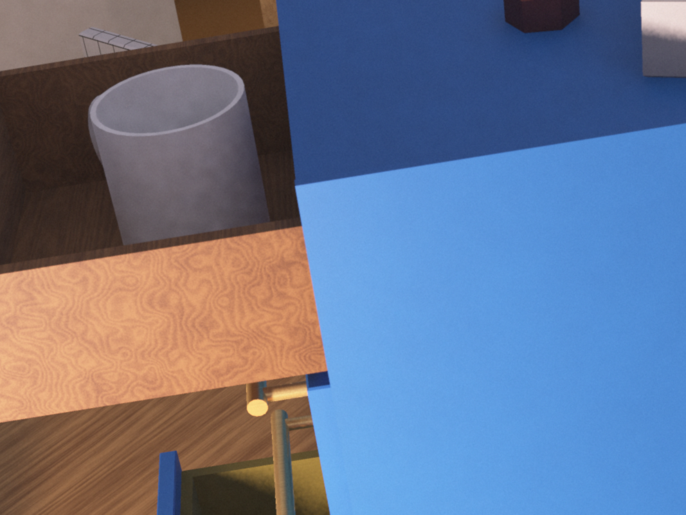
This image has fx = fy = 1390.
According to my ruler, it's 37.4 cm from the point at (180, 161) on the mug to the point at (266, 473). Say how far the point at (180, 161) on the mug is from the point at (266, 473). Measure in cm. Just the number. 37.4
